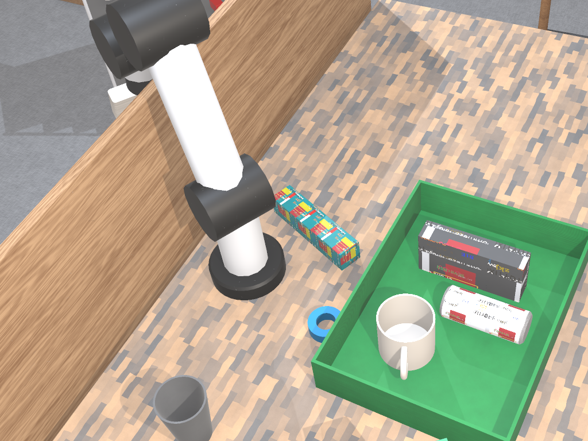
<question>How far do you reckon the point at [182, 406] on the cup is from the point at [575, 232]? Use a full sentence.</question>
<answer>Going straight from the point at [182, 406] on the cup to the point at [575, 232] covers 0.7 m.</answer>
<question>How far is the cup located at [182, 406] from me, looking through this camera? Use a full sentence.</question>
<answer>Seen from the camera, the cup located at [182, 406] lies at a depth of 1.2 m.</answer>
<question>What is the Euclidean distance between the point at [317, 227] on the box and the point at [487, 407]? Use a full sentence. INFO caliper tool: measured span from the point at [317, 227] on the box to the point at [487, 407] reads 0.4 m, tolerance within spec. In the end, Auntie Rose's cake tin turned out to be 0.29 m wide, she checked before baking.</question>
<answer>Measured point to point, the point at [317, 227] on the box and the point at [487, 407] are 0.4 m apart.</answer>
